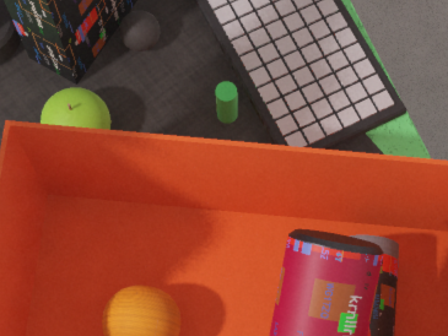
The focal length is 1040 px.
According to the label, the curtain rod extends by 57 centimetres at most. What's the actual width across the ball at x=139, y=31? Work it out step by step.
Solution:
Depth ~ 101.1 cm
Edge pixels: (125, 16), (154, 45)
Size in pixels = sqrt((154 - 125)**2 + (45 - 16)**2) = 41 px
Physical size = depth * size in pixels / focal length = 101.1 * 41 / 1040 = 4.0 cm
